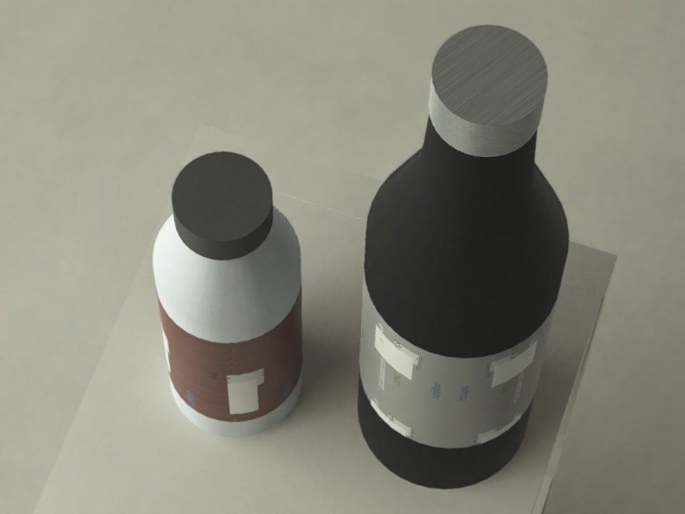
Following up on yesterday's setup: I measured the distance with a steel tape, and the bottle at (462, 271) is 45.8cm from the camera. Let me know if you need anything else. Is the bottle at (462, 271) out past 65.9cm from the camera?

No

